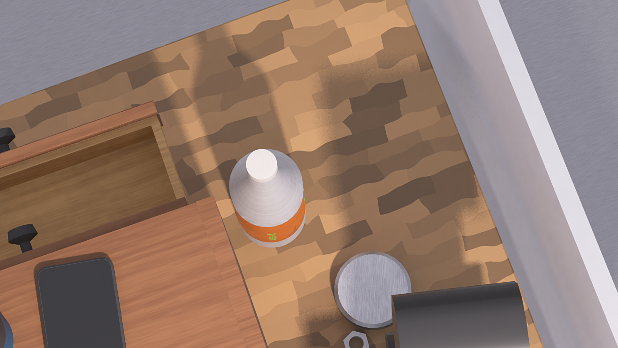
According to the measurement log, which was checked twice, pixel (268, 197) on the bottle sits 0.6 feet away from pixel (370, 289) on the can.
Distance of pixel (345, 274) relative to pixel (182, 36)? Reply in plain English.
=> Straight line: 2.1 feet.
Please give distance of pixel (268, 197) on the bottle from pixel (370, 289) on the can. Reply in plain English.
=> I get 0.6 feet.
